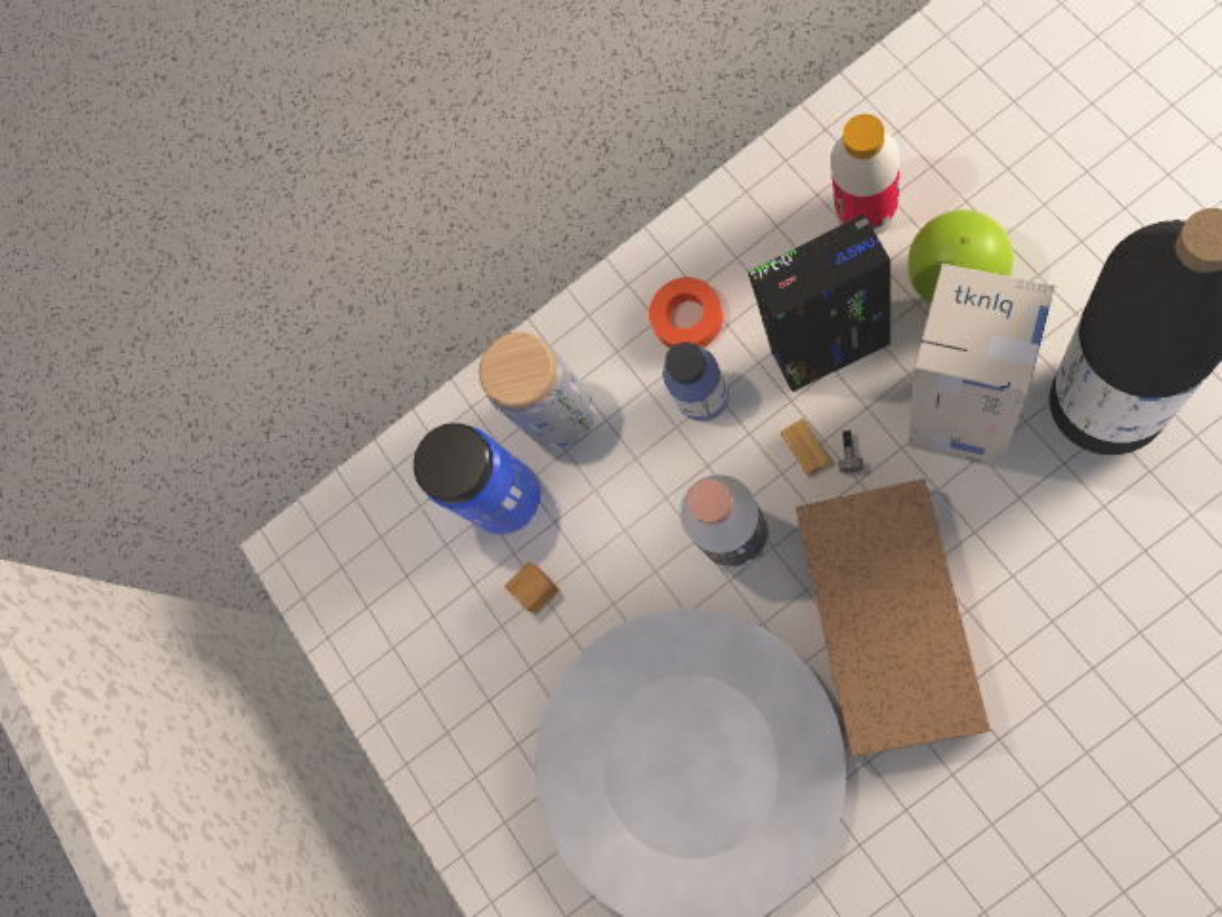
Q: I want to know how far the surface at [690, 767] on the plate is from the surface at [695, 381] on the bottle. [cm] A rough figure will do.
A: Approx. 30 cm
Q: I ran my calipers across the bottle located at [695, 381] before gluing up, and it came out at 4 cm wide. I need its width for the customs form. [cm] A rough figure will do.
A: 4 cm
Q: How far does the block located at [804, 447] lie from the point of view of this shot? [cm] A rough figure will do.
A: Approx. 92 cm
